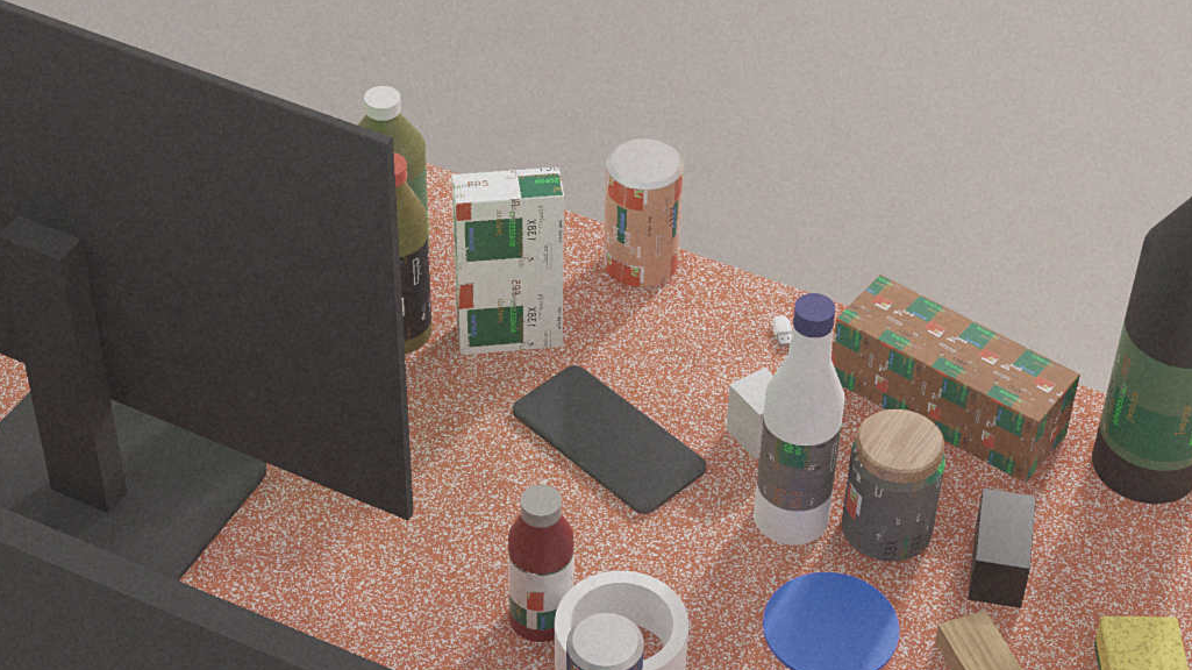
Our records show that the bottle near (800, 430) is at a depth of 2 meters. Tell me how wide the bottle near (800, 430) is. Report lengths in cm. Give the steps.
Distance from the camera = 200.0 cm (given)
Edge pixels: (763, 414), (840, 422)
Size in the image = √((840 - 763)² + (422 - 414)²) = 77 px
Focal length ≈ 2320 px
Real size = distance from the camera × size in the image / focal length = 200.0 × 77 / 2320 = 6.6 cm
